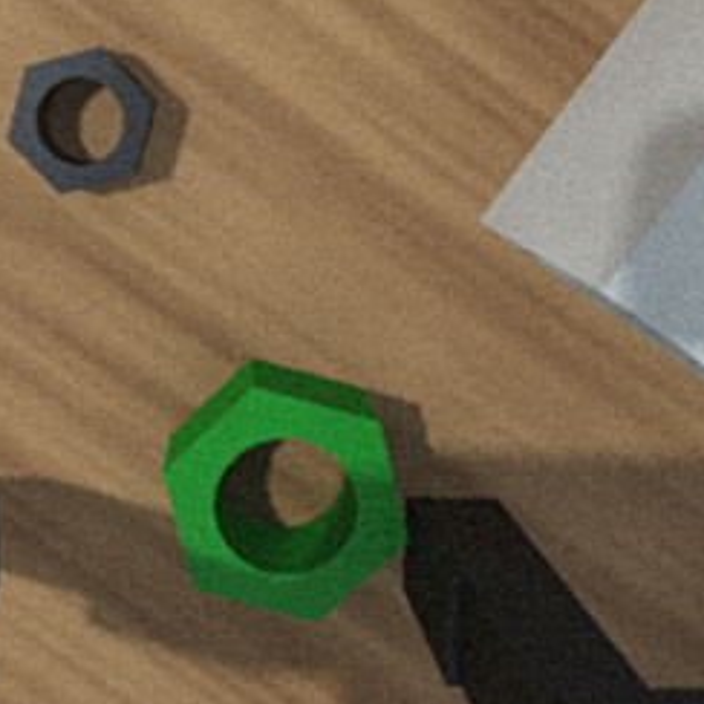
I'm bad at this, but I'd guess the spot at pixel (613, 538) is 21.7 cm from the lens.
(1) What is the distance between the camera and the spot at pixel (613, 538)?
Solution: 18.2 cm
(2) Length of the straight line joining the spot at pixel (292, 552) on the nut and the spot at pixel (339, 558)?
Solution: 1 cm
